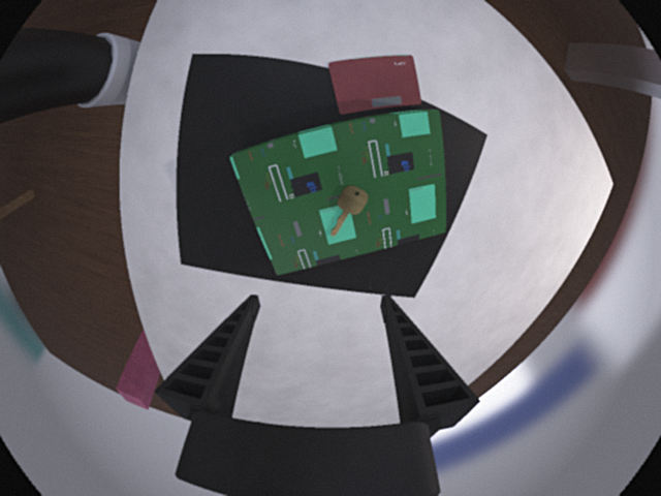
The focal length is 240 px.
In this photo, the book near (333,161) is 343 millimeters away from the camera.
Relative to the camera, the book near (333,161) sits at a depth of 343 millimeters.
